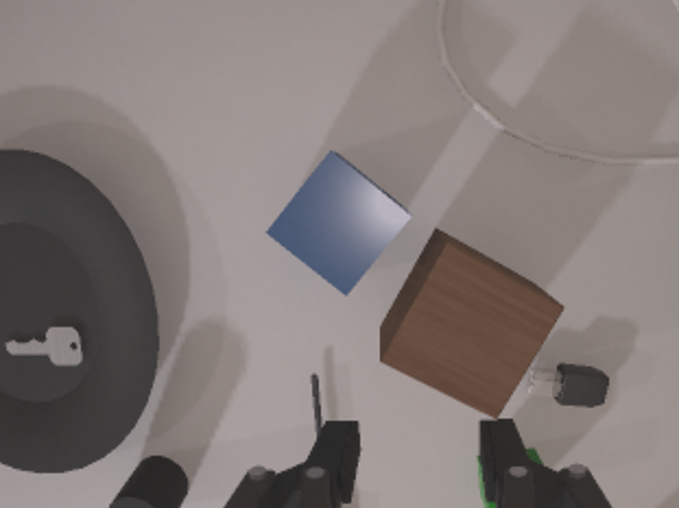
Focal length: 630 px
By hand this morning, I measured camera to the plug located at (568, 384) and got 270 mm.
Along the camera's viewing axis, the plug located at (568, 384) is 270 mm out.
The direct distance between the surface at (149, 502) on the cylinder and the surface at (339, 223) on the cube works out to 152 mm.
